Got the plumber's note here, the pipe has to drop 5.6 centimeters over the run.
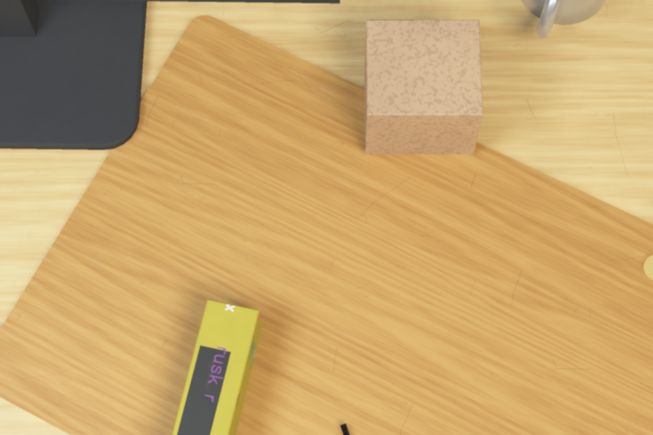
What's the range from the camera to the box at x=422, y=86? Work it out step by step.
Physical size ≈ 8.3 cm
Edge pixels: (364, 87), (481, 87)
Size in the image = 481 - 364 = 117 px
Focal length ≈ 1400 px
Distance from the camera = focal length · physical size / size in the image = 1400 · 8.3 / 117 = 99.3 cm
